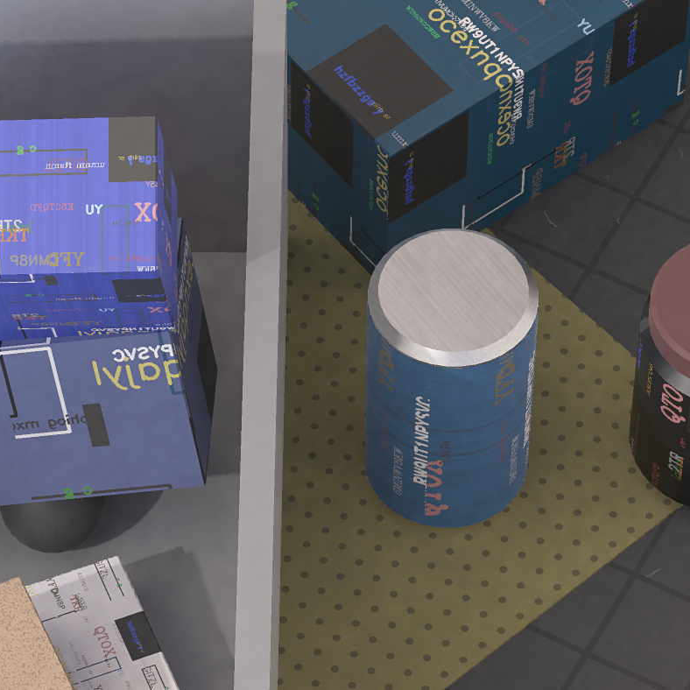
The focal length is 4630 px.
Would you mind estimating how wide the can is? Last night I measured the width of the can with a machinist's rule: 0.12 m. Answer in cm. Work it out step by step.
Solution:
Real size ≈ 12.0 cm (as stated)
Answer: 12.0 cm
